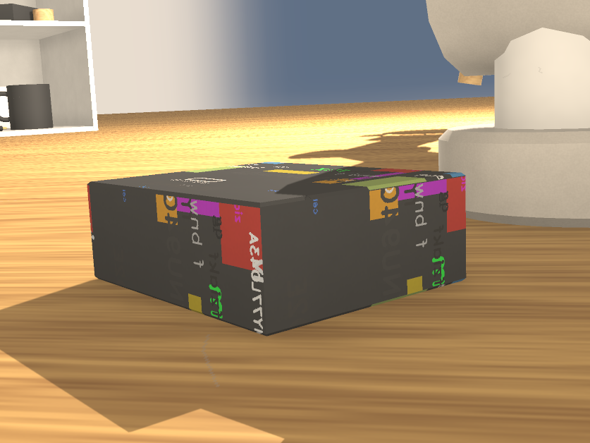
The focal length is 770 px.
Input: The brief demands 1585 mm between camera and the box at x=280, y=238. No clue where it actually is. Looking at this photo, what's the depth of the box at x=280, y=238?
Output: 170 mm
